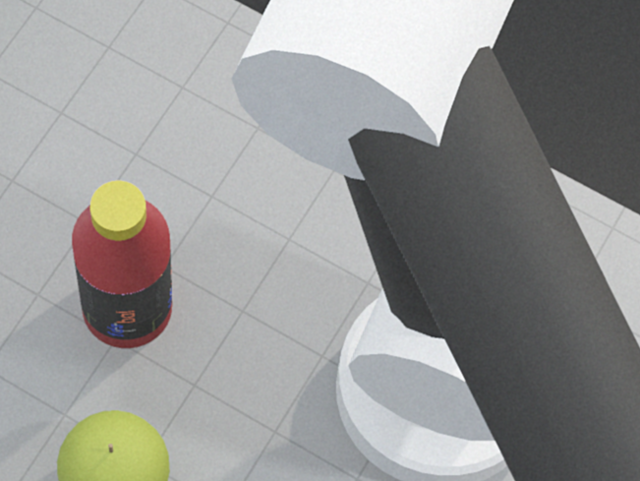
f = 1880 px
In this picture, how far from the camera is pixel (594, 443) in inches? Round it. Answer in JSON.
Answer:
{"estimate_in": 30}
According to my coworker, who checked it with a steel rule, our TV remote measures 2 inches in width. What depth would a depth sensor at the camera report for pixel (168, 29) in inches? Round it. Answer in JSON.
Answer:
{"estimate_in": 49}
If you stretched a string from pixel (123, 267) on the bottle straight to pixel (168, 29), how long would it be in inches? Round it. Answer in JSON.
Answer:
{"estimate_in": 10}
